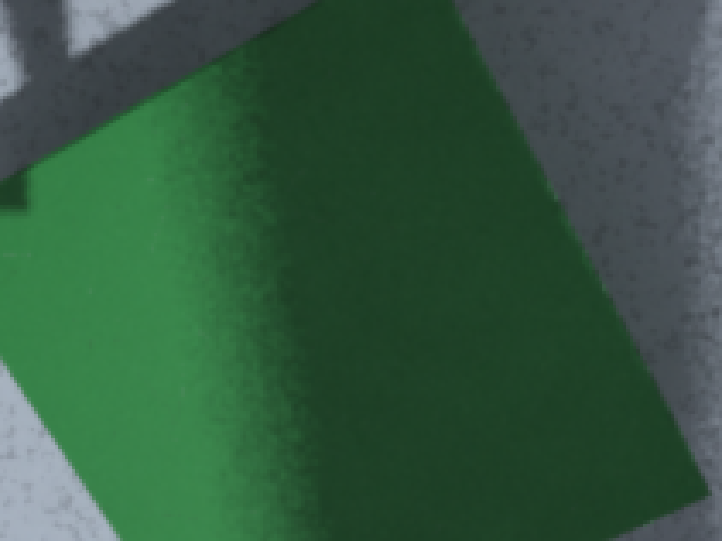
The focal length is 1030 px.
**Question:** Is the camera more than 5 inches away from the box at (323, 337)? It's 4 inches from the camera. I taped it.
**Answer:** no

